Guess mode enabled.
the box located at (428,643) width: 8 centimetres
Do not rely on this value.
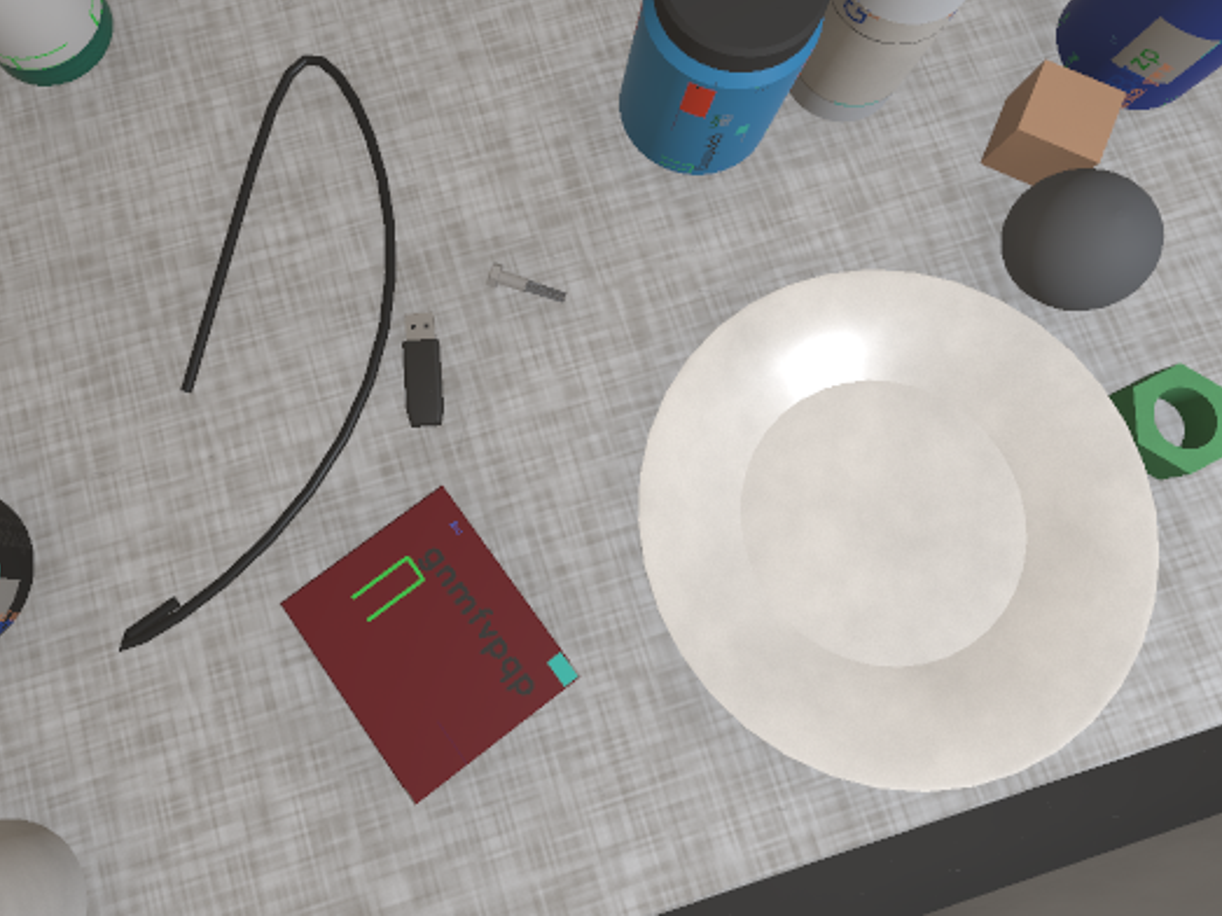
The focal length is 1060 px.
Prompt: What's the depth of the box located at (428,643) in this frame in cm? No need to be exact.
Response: The depth of the box located at (428,643) is 39 centimetres.

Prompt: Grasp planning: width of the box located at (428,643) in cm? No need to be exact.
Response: The physical width of the box located at (428,643) comes out to 7 centimetres.

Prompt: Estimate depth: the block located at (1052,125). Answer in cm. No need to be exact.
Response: The camera depth at the block located at (1052,125) is 43 centimetres.

